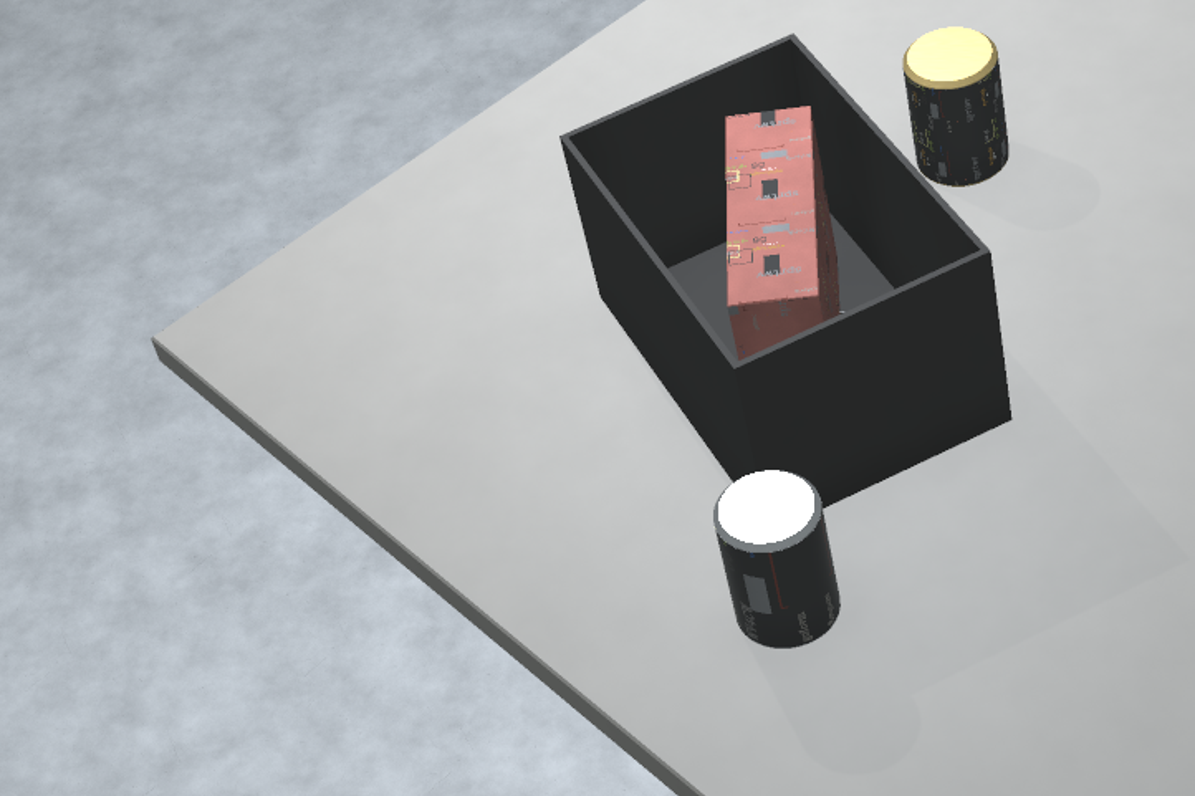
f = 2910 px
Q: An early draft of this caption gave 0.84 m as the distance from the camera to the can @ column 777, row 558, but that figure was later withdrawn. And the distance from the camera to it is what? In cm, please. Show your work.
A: Physical size ≈ 7.2 cm
Edges: (726, 571), (829, 548)
Size in pixels = √((829 − 726)² + (571 − 548)²) = 106 px
Distance from the camera = focal length × physical size / size in pixels = 2910 × 7.2 / 106 = 197.7 cm
